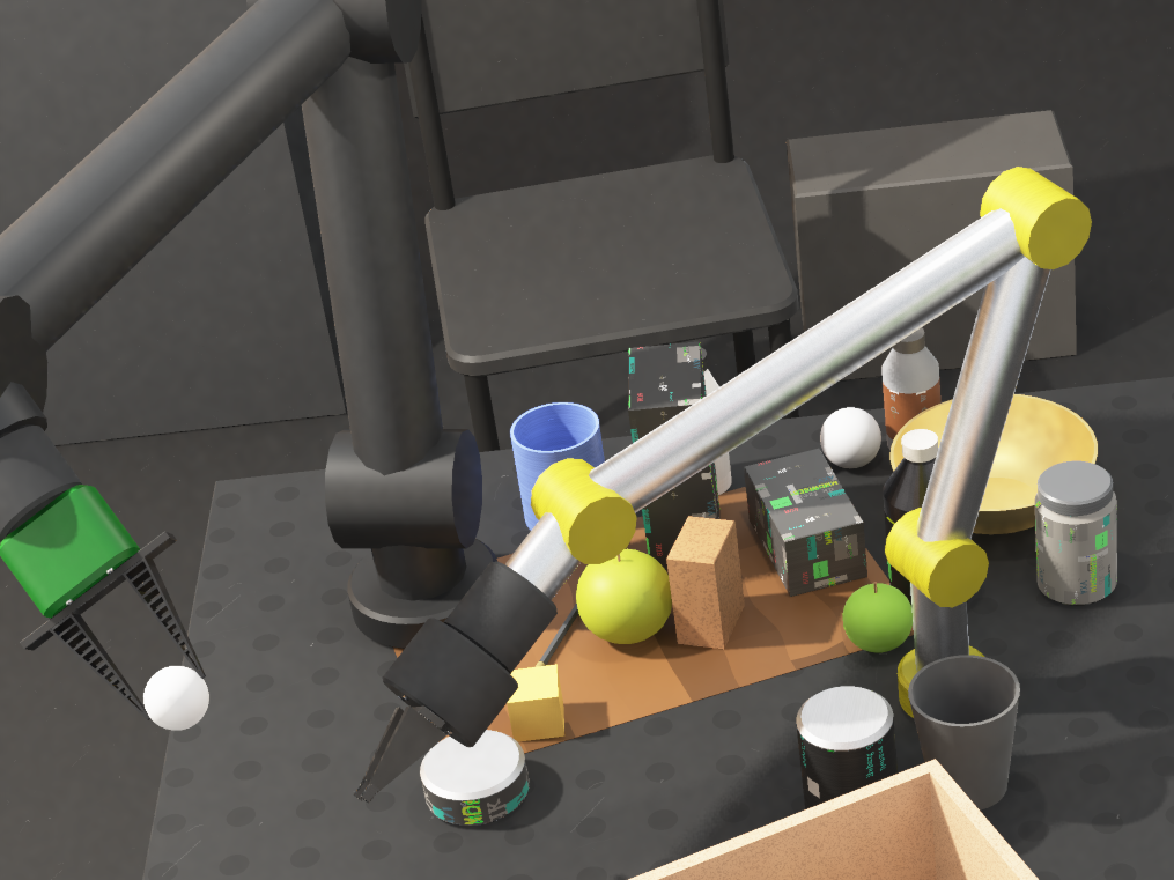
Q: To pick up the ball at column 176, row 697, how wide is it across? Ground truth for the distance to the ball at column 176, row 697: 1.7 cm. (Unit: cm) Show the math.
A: 1.7 cm can't be right, so I'll go by the picture.
Distance from the camera ≈ 173.0 cm
Edges: (144, 698), (208, 698)
Apparent size = 208 - 144 = 64 px
Focal length ≈ 2630 px
True size = distance from the camera · apparent size / focal length = 173.0 · 64 / 2630 = 4.2 cm
